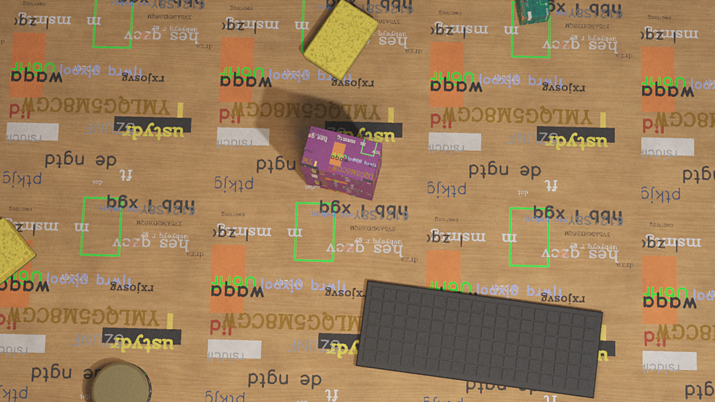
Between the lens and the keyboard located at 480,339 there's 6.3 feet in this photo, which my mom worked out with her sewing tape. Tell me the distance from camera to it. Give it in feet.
6.3

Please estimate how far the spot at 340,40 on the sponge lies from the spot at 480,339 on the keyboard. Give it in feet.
1.7

